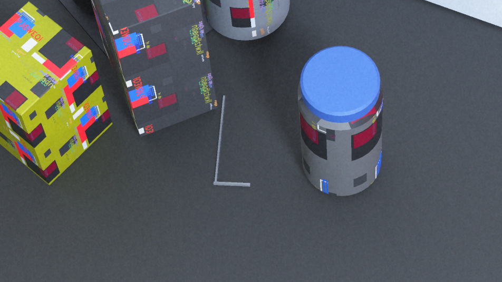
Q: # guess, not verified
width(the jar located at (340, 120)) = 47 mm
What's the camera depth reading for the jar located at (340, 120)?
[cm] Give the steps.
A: Real size: about 6.1 cm
Edges: (299, 120), (382, 120)
Apparent size = 382 - 299 = 83 px
Focal length: about 1580 px
Depth = focal length * real size / apparent size = 1580 * 6.1 / 83 = 116.1 cm
